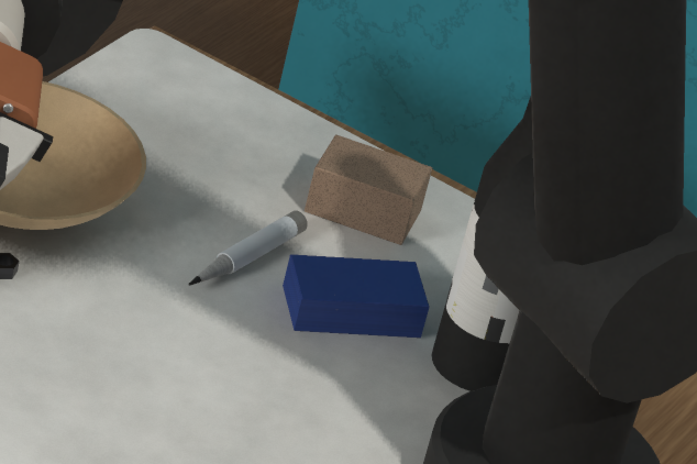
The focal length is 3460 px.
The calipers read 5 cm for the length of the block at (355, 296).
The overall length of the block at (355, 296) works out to 5 cm.
